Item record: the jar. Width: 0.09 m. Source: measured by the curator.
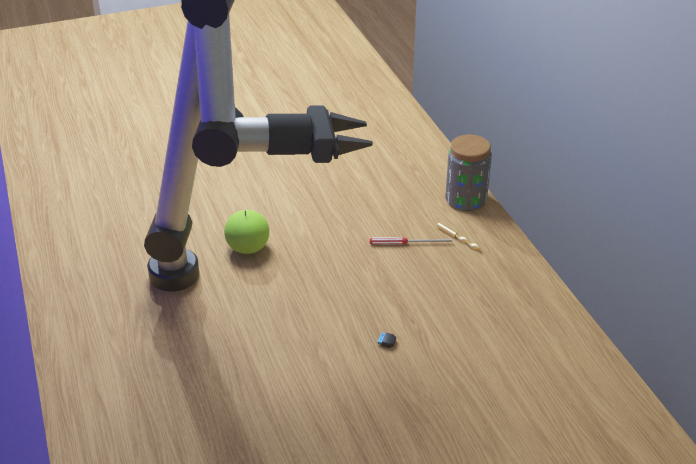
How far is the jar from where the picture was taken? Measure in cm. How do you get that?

True size ≈ 9.0 cm (your figure)
Endpoints: (447, 170), (489, 174)
Apparent size = √((489 - 447)² + (174 - 170)²) = 42 px
Focal length ≈ 990 px
Depth = focal length × true size / apparent size = 990 × 9.0 / 42 = 212.1 cm
